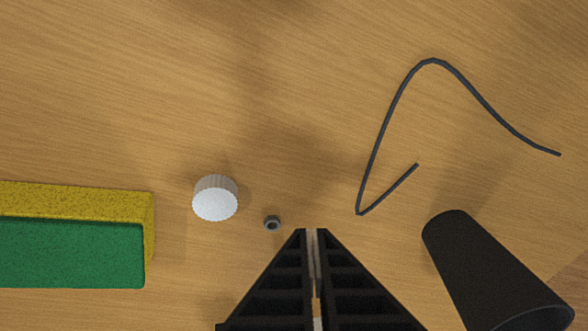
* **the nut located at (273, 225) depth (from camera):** 27.7 centimetres.
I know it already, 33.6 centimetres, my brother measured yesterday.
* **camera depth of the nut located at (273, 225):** 33.6 centimetres.
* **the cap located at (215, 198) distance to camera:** 28.2 centimetres.
